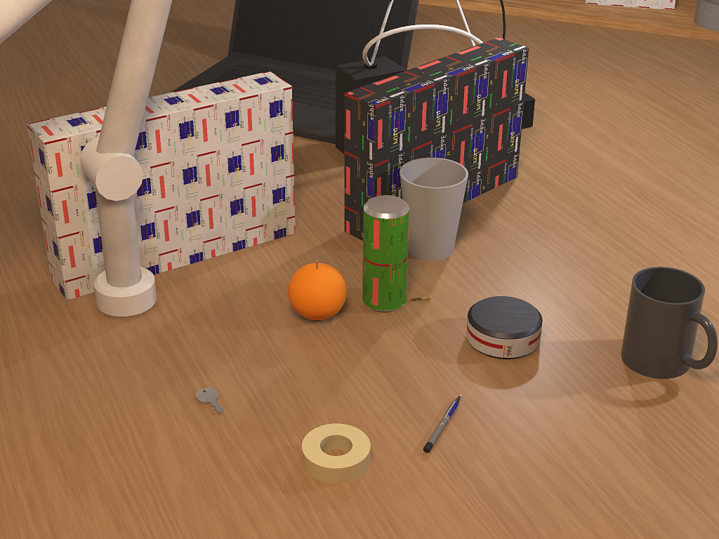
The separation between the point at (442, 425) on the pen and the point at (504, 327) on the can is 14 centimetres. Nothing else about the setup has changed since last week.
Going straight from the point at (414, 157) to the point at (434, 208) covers 8.6 centimetres.
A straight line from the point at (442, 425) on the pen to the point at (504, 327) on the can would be 14 centimetres long.
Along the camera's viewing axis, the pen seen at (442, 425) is 102.3 centimetres out.
